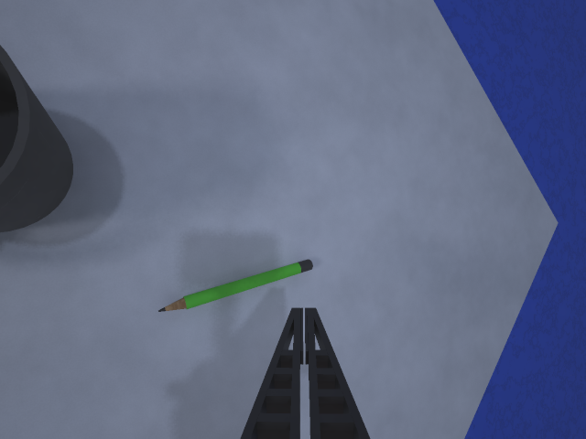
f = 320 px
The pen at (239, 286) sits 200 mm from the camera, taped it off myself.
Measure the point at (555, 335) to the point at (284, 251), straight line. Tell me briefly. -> Straight line: 2370 mm.
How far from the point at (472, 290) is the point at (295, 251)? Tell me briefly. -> 208 mm
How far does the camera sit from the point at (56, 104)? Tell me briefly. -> The depth is 165 mm.
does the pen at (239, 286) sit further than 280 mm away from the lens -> no
